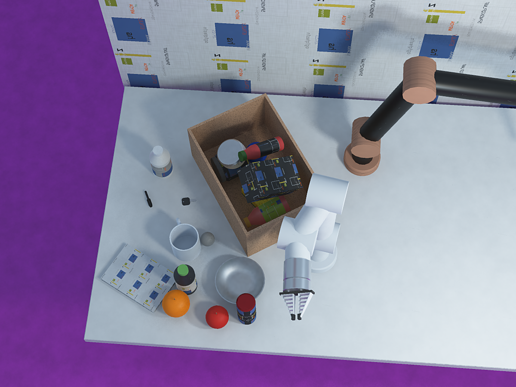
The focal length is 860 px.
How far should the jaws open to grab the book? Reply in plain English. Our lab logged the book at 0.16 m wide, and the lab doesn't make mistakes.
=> From what you told me, 0.16 m.
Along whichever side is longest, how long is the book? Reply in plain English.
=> 0.23 m end to end.
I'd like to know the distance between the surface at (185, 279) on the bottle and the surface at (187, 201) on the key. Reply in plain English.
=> Straight line: 0.38 m.
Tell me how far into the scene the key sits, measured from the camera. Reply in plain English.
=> The camera is 3.24 m from the key.
